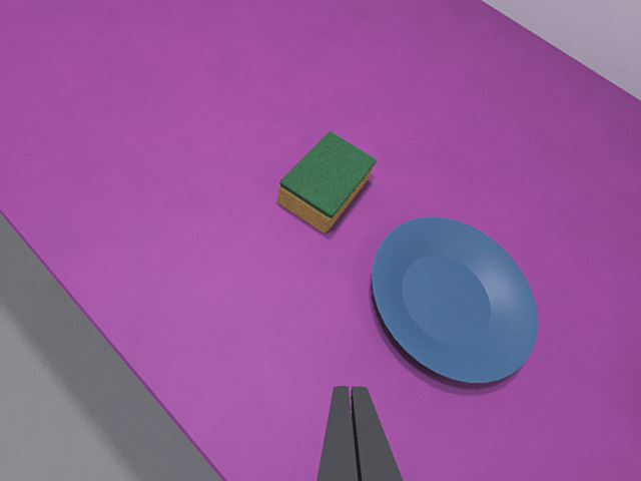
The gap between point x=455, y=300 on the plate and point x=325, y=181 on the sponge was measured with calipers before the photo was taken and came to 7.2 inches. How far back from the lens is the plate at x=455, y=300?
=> The depth is 15.2 inches.
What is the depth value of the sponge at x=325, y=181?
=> Depth: 15.2 inches.
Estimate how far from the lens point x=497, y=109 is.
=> It's 22.9 inches away.
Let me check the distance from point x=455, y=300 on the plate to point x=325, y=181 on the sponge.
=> I get 7.2 inches.
